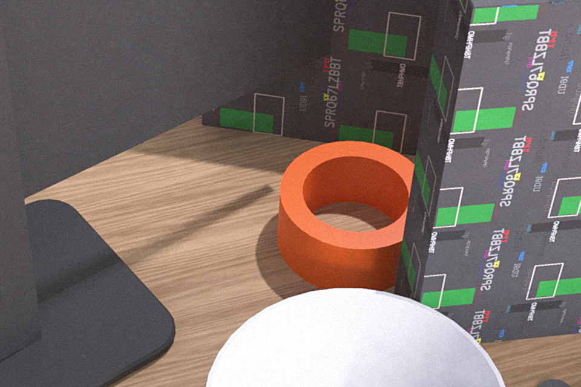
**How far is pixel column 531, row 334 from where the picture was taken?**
~937 millimeters

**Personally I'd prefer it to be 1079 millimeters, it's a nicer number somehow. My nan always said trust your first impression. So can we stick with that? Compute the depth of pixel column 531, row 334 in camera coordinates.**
~937 millimeters

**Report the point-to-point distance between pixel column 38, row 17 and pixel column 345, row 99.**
~324 millimeters

